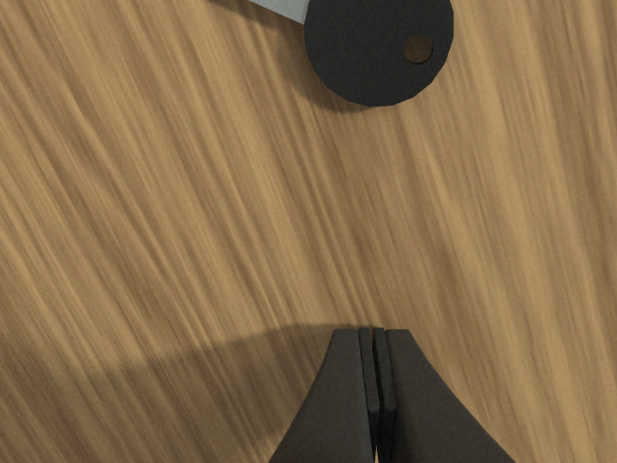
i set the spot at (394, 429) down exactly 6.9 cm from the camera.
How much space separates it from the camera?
6.9 cm

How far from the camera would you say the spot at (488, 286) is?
7.8 cm

